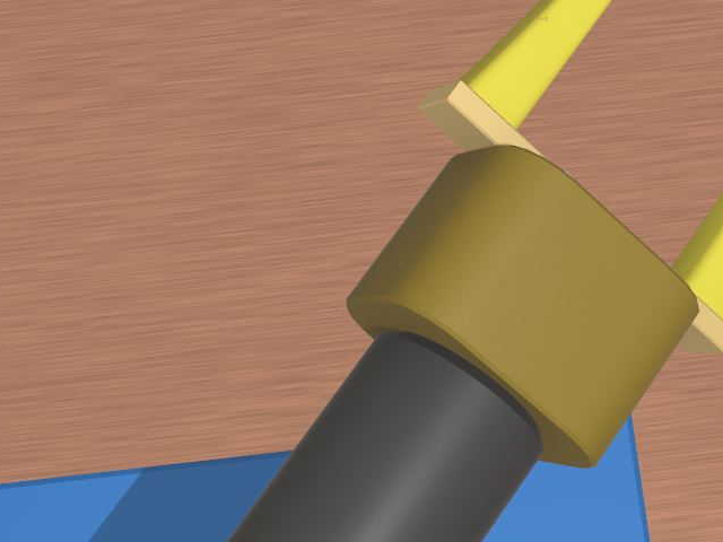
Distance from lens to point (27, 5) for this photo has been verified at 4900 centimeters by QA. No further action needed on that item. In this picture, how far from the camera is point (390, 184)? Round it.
approximately 143 centimeters
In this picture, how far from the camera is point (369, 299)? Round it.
approximately 37 centimeters
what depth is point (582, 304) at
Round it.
approximately 36 centimeters
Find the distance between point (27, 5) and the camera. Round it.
That 4900 centimeters doesn't fit this picture. I'd estimate 147 centimeters.
